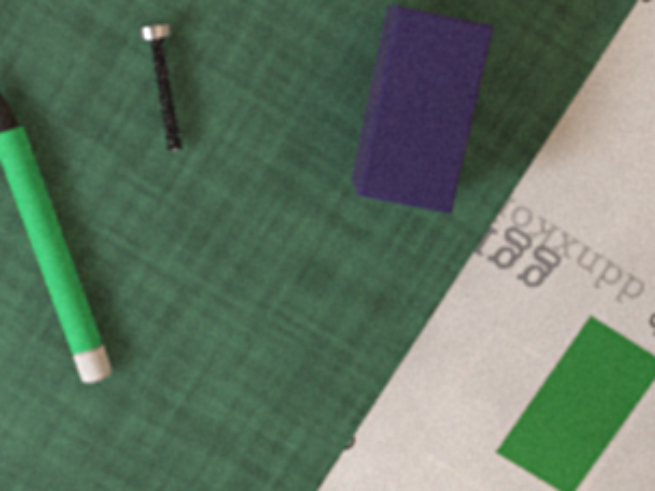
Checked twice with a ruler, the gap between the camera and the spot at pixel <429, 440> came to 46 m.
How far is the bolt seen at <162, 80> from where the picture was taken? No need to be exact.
43 cm
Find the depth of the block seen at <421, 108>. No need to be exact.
40 cm
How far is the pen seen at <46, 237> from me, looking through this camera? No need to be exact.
43 cm
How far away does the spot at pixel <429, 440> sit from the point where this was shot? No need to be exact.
That 46 m doesn't fit this picture. I'd estimate 46 cm.
